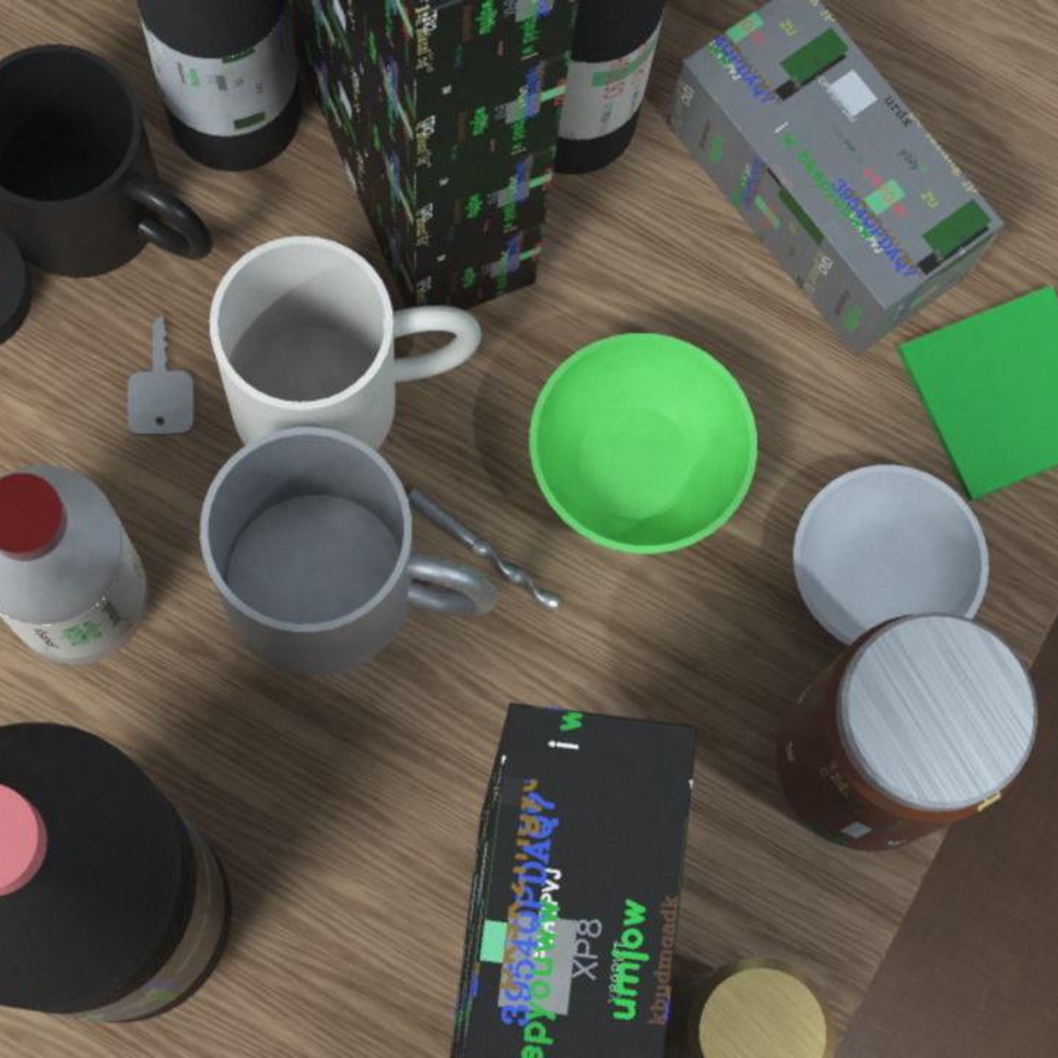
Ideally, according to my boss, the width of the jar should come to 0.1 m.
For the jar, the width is 0.08 m.
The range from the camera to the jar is 0.81 m.
